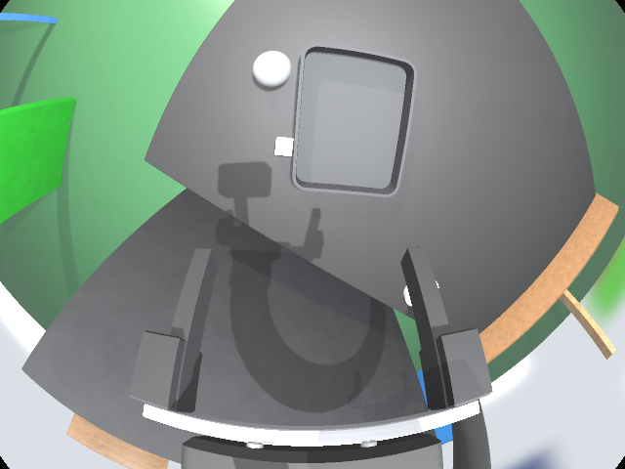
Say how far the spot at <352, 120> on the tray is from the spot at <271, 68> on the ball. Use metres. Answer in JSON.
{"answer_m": 0.152}
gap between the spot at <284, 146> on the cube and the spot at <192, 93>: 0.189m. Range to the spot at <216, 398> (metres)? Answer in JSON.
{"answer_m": 0.361}
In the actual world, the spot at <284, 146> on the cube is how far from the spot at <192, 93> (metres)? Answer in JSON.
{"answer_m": 0.189}
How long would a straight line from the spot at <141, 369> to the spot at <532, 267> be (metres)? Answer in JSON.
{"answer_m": 0.922}
